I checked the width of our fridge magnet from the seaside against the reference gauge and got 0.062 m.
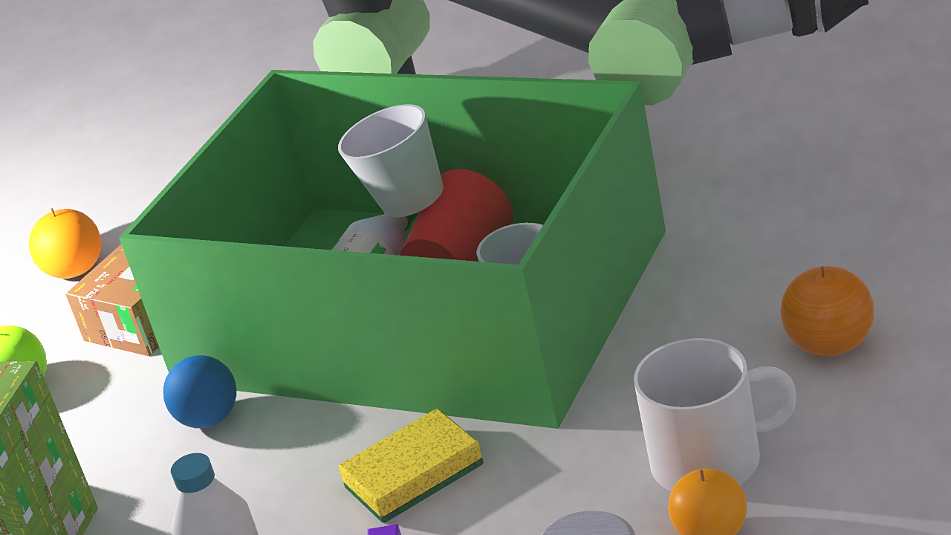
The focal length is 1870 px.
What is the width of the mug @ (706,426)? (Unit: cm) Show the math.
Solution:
Distance ≈ 150.3 cm
Edge pixels: (641, 418), (795, 403)
Size in pixels = sqrt((795 - 641)^2 + (418 - 403)^2) = 155 px
Actual size = distance * size in pixels / focal length = 150.3 * 155 / 1870 = 12.5 cm
